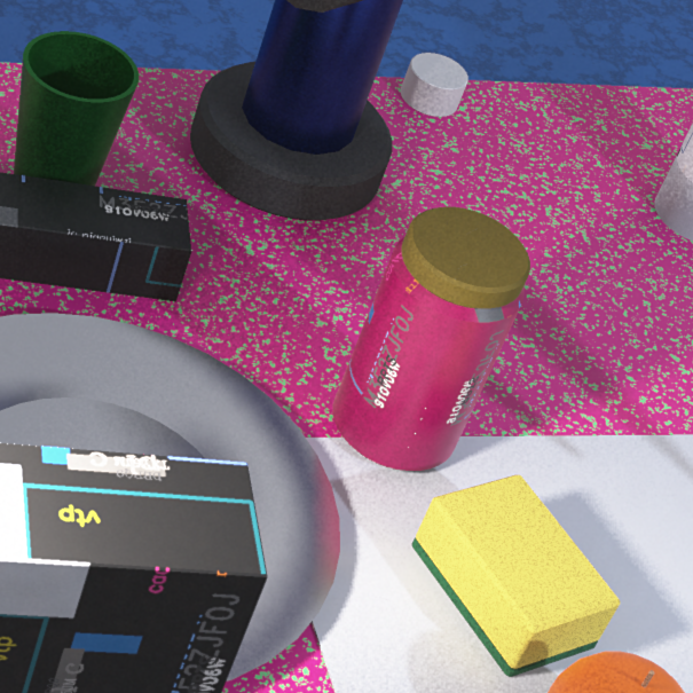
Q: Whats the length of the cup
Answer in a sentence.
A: The longest visible dimension of the cup is 8.8cm.
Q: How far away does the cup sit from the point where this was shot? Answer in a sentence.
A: The depth at the cup is 114.1cm.
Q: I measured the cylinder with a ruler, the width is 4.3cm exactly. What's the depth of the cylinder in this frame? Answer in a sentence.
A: The depth at the cylinder is 143.5cm.
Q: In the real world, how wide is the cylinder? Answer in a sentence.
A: The true width of the cylinder is 4.3cm.
